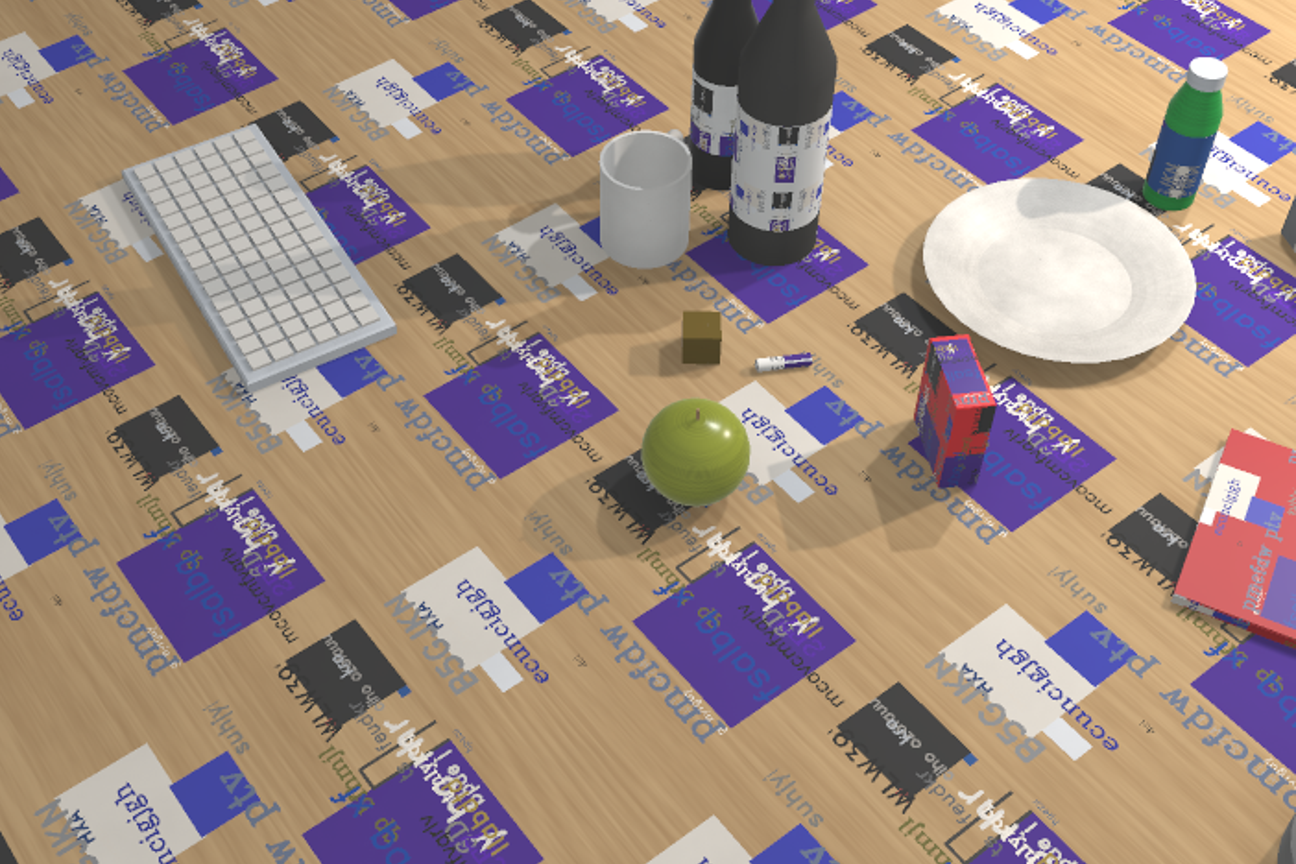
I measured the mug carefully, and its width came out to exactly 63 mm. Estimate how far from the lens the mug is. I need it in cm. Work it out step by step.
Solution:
Physical size = 6.3 cm (given)
Opposite edges: (600, 198), (689, 198)
Apparent size = 689 - 600 = 89 px
Focal length ≈ 1660 px
Depth = focal length · physical size / apparent size = 1660 · 6.3 / 89 = 117.5 cm
